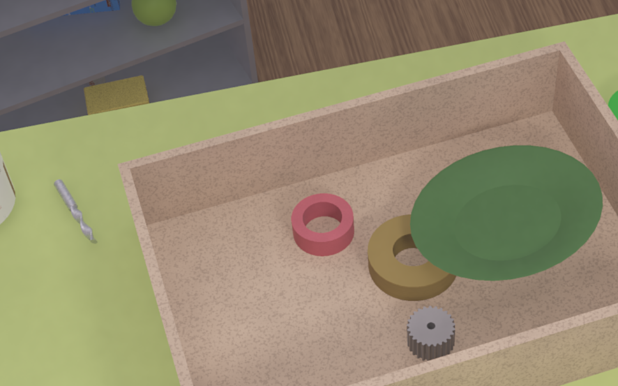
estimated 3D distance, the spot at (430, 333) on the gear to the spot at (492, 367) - 7.1 cm
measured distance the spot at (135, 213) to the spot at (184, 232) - 8.4 cm
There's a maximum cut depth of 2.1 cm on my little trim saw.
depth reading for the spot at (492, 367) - 84.1 cm
